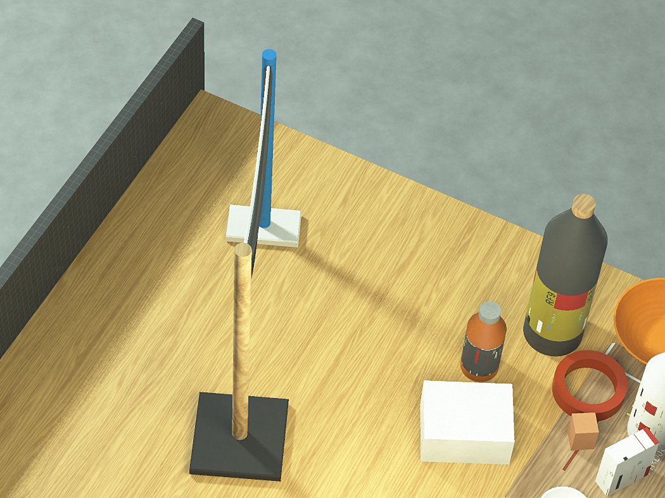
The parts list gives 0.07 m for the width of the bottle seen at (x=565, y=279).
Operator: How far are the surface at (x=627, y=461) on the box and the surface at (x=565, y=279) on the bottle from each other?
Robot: 0.21 m
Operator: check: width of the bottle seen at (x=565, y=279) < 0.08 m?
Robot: yes
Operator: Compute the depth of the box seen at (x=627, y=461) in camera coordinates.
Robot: The depth is 2.21 m.
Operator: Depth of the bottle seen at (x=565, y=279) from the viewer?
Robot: That's 2.24 m.
